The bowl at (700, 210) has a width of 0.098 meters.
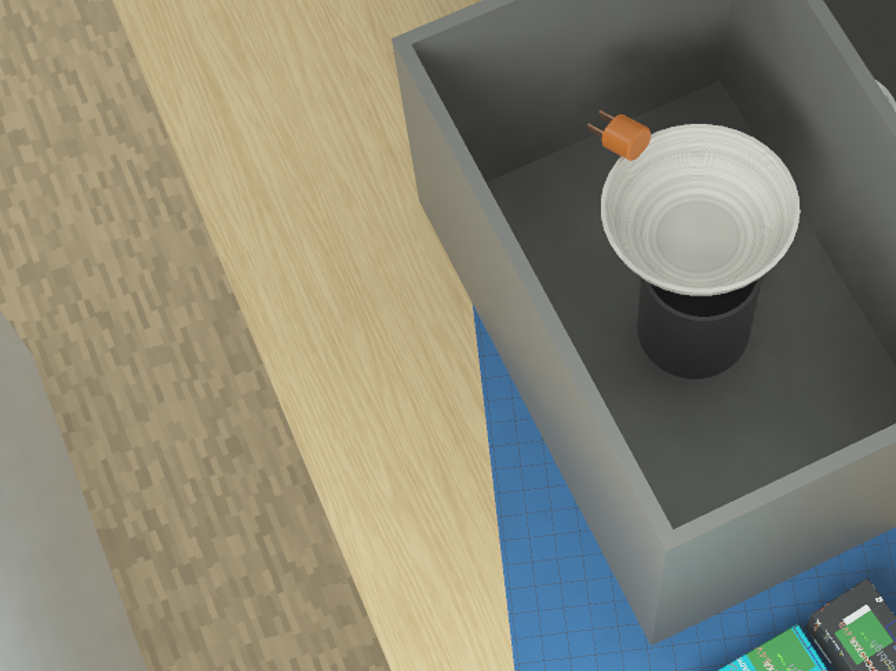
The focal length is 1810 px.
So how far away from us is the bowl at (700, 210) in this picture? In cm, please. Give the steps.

Real size ≈ 9.8 cm (from the question)
Edges: (628, 263), (775, 154)
Size in the image = sqrt((775 - 628)^2 + (263 - 154)^2) = 183 px
Distance = focal length * real size / size in the image = 1810 * 9.8 / 183 = 96.9 cm
